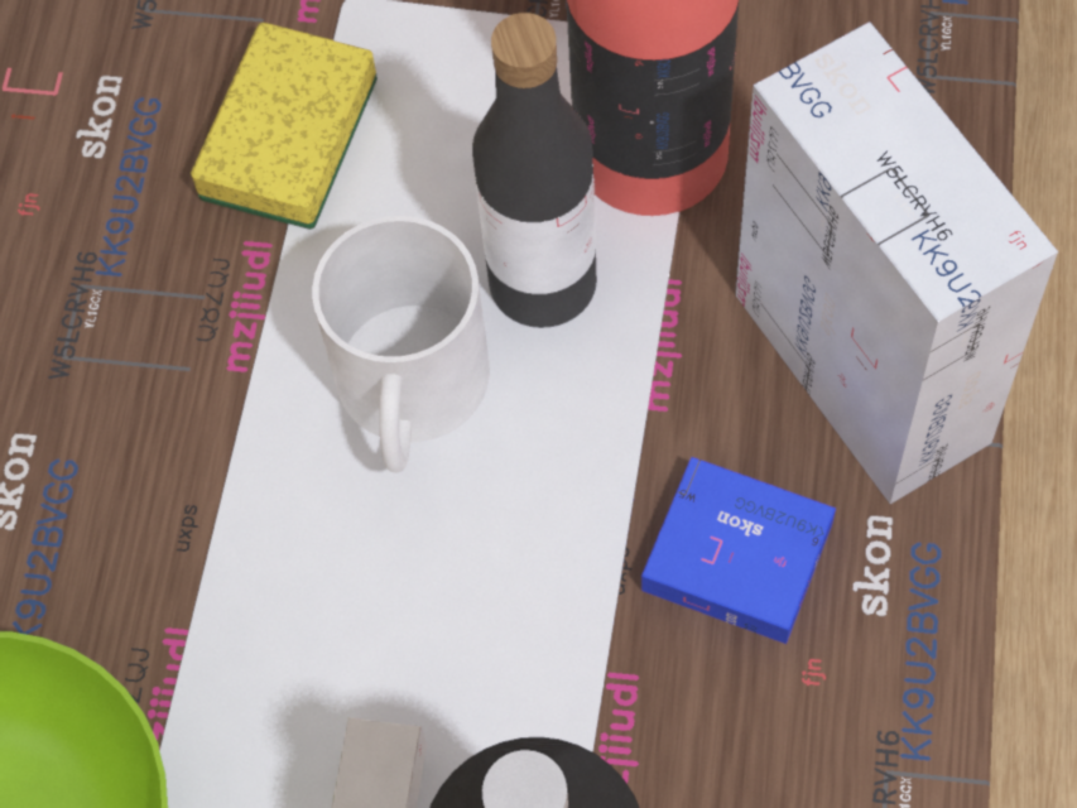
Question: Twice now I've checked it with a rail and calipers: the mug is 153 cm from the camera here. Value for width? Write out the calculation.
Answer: Distance = 153.0 cm (as stated)
Endpoints: (330, 361), (482, 319)
Size in the image = sqrt((482 - 330)^2 + (361 - 319)^2) = 158 px
Focal length ≈ 2240 px
Real size = distance * size in the image / focal length = 153.0 * 158 / 2240 = 10.8 cm
